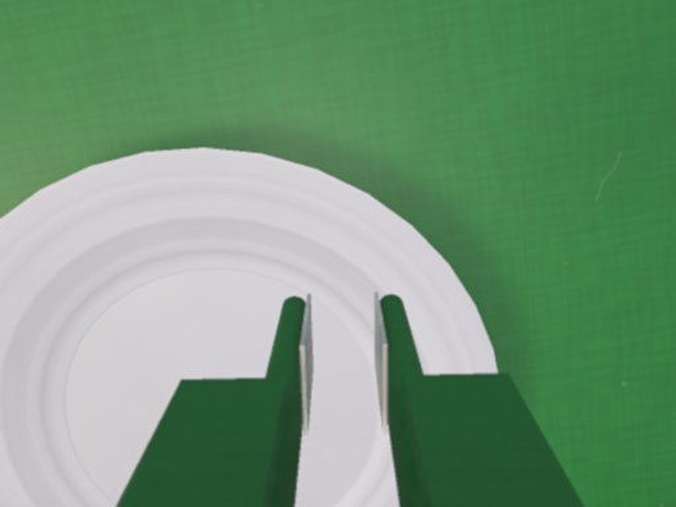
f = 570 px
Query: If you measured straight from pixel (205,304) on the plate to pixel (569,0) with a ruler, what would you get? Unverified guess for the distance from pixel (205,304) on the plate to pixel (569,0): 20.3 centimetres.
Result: 18 centimetres
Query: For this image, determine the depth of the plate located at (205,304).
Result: 23.2 centimetres
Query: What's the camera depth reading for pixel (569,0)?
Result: 20.8 centimetres
